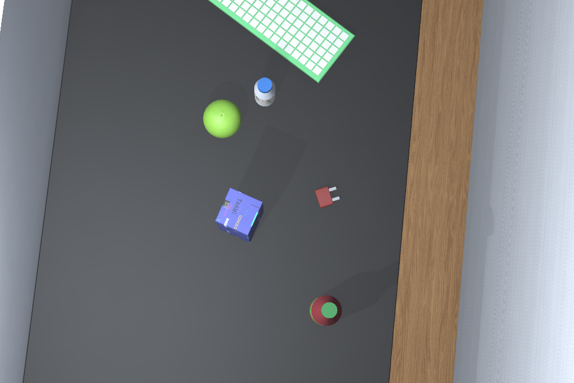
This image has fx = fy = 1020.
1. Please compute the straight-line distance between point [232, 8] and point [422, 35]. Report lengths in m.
0.88 metres
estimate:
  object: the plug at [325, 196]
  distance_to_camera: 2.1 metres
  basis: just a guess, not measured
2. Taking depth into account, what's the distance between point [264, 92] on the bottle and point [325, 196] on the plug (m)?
0.26 metres
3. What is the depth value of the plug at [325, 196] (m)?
2.17 metres
